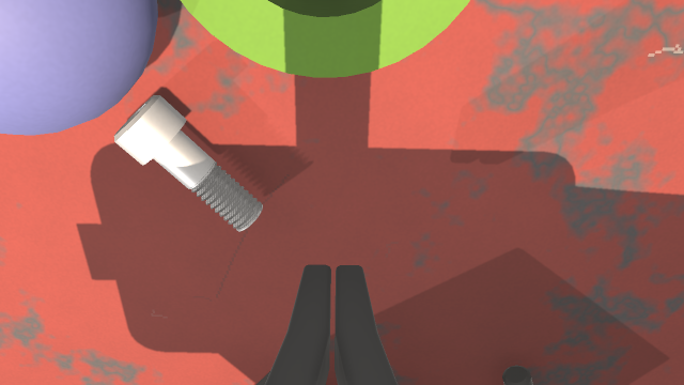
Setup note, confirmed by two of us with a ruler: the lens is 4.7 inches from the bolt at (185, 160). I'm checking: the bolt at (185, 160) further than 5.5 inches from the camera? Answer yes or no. no
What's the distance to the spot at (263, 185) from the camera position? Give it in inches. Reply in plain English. That's 5.3 inches.
